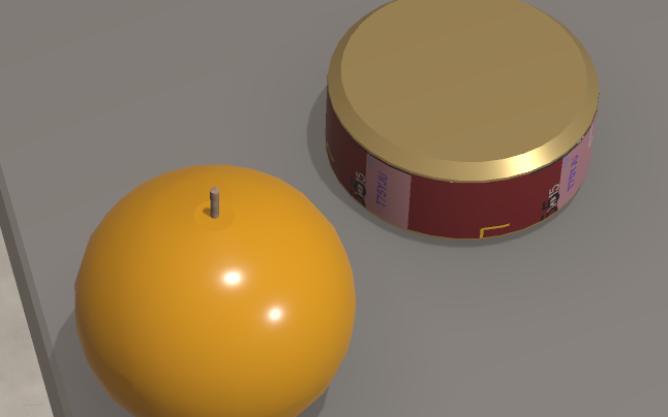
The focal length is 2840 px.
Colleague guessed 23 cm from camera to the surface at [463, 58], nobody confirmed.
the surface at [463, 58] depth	89 cm.
